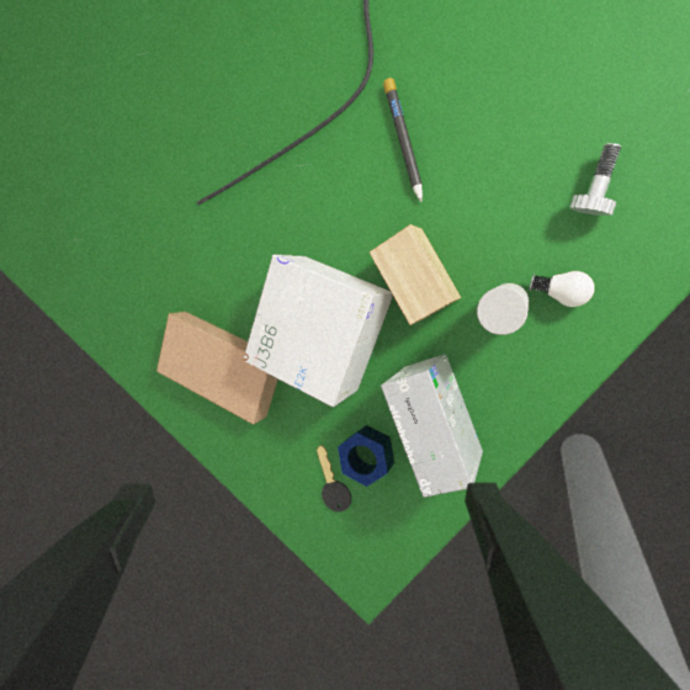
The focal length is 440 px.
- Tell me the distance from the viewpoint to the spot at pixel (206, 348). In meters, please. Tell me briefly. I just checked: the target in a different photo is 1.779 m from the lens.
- Maybe 0.384 m.
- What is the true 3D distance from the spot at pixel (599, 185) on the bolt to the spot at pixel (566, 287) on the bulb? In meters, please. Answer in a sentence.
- My estimate is 0.062 m.
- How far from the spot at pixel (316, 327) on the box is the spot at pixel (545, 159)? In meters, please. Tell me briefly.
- Somewhere around 0.185 m.
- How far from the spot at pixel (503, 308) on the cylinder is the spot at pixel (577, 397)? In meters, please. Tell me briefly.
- 0.11 m
